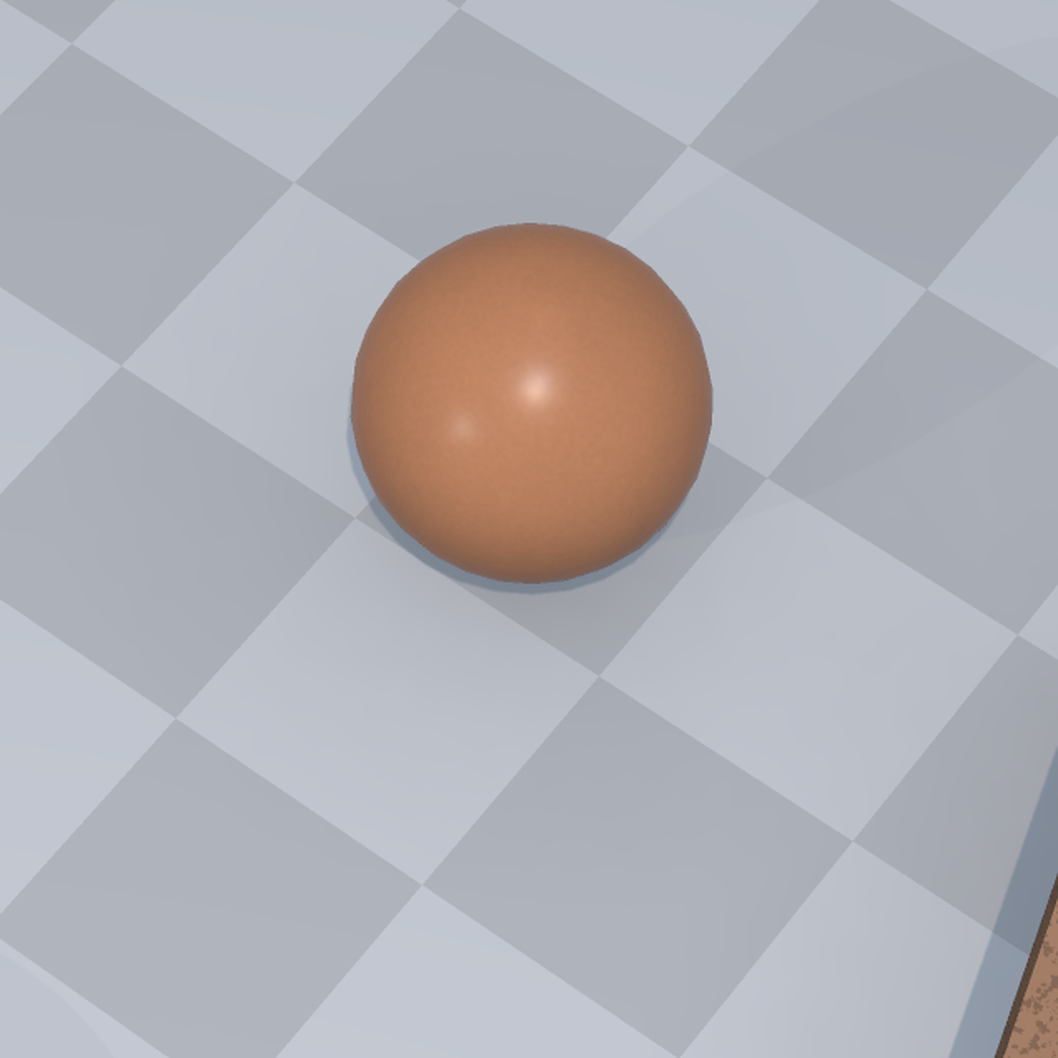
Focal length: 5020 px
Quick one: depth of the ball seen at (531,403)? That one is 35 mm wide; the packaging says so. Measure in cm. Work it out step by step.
Physical size ≈ 3.5 cm (your figure)
Endpoints: (404, 530), (658, 276)
Apparent size = sqrt((658 - 404)^2 + (530 - 276)^2) = 359 px
Distance from the camera = focal length * physical size / apparent size = 5020 * 3.5 / 359 = 48.9 cm
